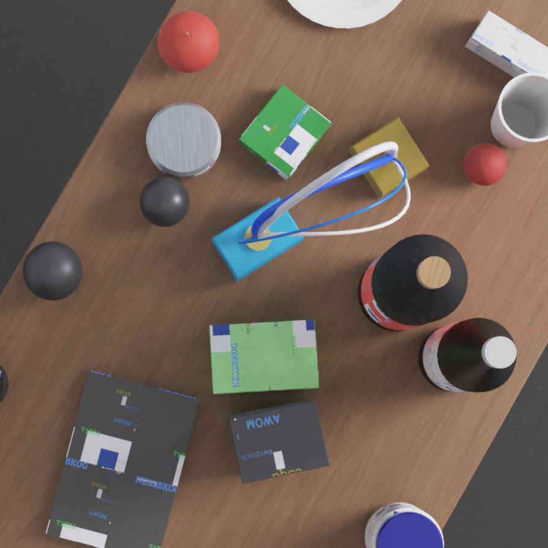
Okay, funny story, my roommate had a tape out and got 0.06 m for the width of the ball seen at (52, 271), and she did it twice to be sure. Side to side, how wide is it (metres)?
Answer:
That's given as 0.06 m.
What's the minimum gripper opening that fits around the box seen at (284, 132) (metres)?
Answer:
0.07 m
